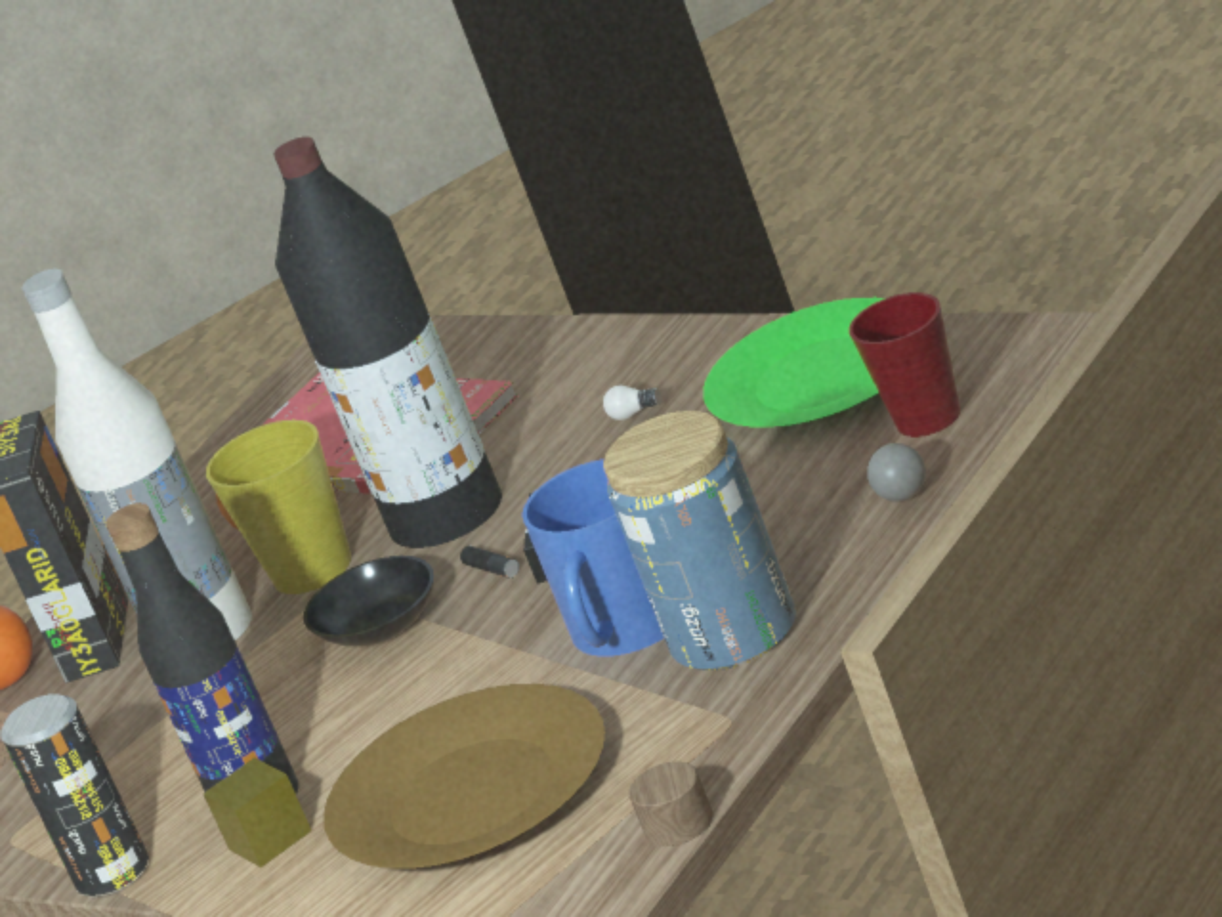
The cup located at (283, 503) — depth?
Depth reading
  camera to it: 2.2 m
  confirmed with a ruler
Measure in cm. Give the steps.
Depth = 220.0 cm (as stated)
So the depth is 220.0 cm.
